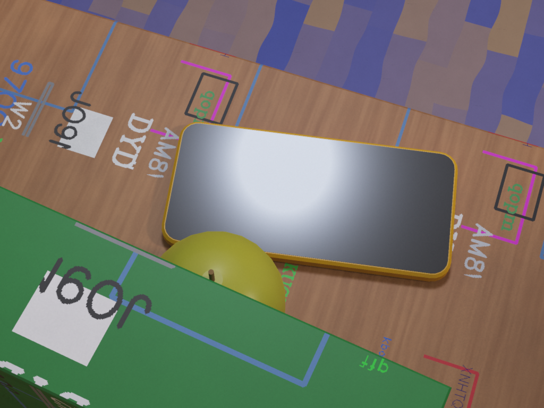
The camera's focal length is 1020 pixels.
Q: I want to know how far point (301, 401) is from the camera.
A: 32.6 cm, roughly.
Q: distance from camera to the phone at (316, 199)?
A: 54.2 cm, roughly.
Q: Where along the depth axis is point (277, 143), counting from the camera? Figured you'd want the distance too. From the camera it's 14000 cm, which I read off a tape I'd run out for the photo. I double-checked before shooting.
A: Roughly 55.5 cm. The 14000 cm figure must have the wrong number or unit.
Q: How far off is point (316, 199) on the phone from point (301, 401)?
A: About 22.5 cm.
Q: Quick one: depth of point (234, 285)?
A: Around 46.5 cm.
